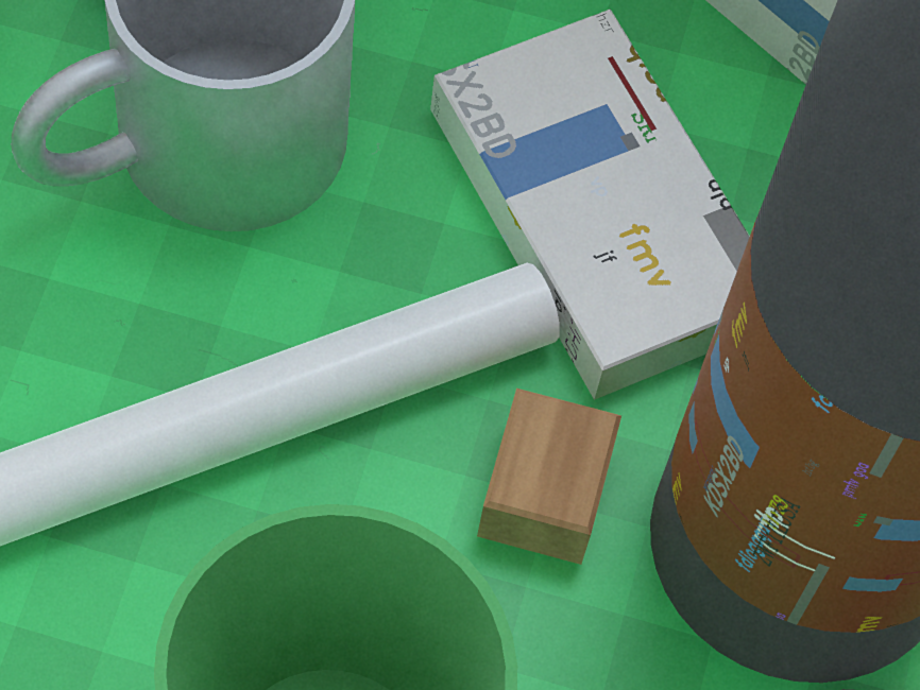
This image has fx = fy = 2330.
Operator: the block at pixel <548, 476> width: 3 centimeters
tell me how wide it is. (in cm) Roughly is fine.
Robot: 3
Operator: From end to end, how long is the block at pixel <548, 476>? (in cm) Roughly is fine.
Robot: 4
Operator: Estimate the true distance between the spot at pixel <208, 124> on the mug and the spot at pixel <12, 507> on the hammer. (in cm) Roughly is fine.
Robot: 12
